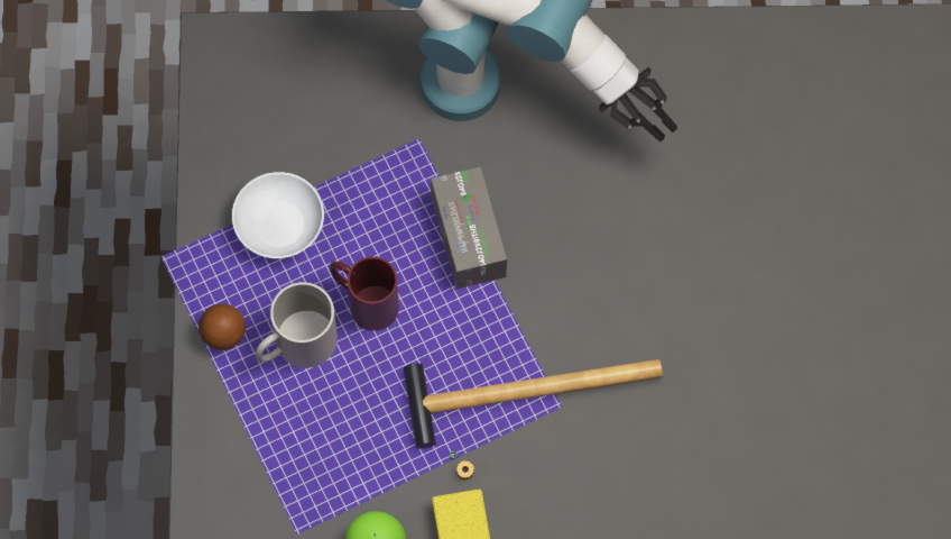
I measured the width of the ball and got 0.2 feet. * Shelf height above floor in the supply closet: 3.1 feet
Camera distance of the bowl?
11.7 feet

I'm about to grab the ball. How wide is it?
0.2 feet

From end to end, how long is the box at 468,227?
0.5 feet

